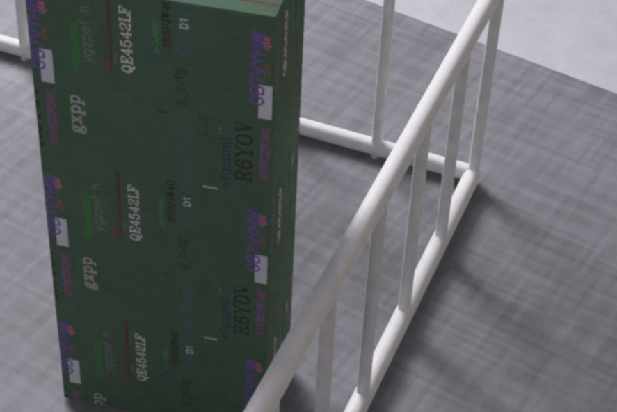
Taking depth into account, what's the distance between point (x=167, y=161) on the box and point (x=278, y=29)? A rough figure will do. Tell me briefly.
Approximately 7 centimetres.
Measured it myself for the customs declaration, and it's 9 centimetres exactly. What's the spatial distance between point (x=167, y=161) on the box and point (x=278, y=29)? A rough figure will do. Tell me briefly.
9 centimetres
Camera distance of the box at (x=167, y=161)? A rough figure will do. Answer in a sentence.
That's 65 centimetres.
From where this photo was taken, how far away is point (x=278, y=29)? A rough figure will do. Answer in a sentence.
It's 59 centimetres away.
